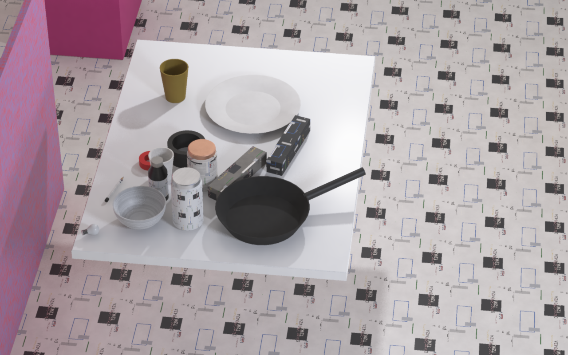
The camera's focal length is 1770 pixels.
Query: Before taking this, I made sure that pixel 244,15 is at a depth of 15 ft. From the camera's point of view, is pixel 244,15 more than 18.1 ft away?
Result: no
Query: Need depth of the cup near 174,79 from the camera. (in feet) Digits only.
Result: 11.5
